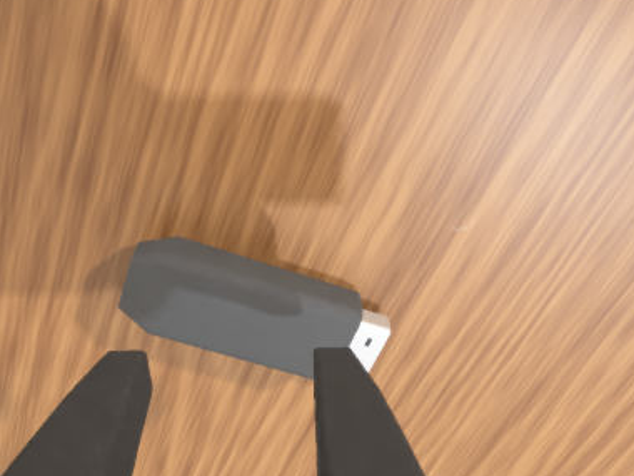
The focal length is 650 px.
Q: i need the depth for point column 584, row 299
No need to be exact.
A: 0.12 m
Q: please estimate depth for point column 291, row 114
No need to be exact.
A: 0.1 m
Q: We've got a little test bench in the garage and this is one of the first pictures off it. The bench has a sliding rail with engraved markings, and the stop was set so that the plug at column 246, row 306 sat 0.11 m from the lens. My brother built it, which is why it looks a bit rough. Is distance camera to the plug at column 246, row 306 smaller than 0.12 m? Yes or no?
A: Yes
